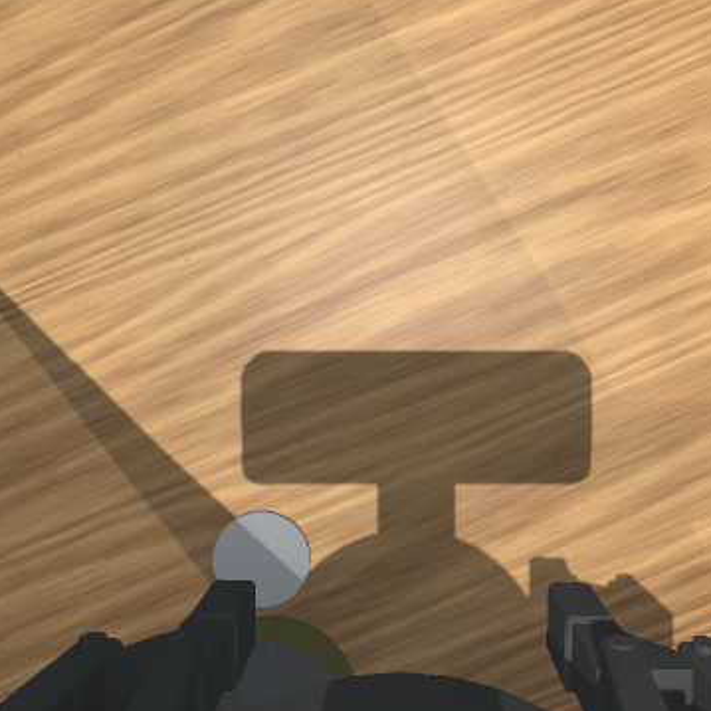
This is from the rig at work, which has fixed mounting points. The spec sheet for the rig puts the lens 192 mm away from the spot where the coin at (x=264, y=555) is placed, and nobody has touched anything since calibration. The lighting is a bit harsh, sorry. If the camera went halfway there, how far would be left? 96 mm
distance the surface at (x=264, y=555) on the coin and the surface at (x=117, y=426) 52 mm
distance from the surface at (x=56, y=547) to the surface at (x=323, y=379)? 85 mm
